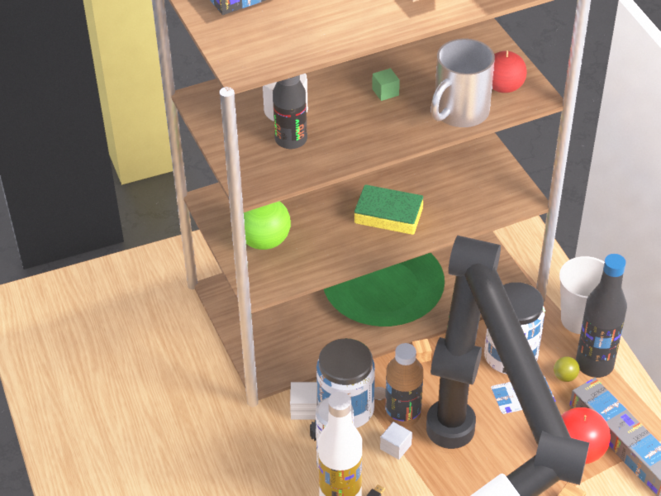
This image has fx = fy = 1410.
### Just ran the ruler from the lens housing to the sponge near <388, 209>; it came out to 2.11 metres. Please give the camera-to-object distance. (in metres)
2.11

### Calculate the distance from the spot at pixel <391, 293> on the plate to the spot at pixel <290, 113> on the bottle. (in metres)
0.5

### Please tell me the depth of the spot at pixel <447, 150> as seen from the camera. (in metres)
2.24

